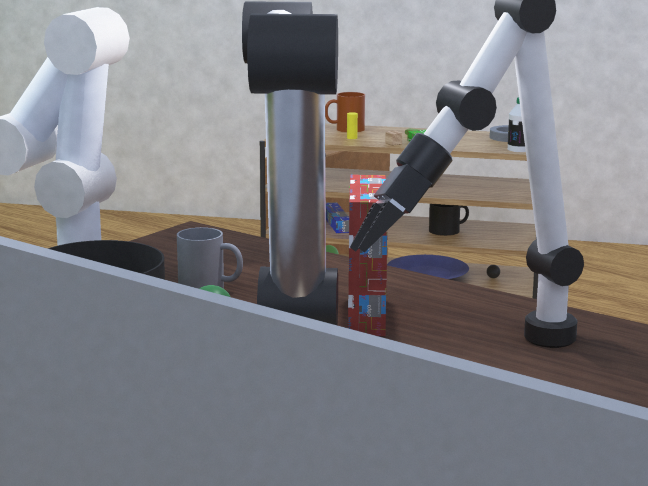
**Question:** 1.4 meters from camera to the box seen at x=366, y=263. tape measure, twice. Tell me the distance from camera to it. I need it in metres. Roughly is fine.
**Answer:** 1.4 meters

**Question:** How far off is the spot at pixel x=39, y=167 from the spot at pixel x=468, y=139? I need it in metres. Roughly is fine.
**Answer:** Approx. 1.8 meters

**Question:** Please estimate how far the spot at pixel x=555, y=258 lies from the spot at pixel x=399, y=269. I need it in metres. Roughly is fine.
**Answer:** Approx. 0.3 meters

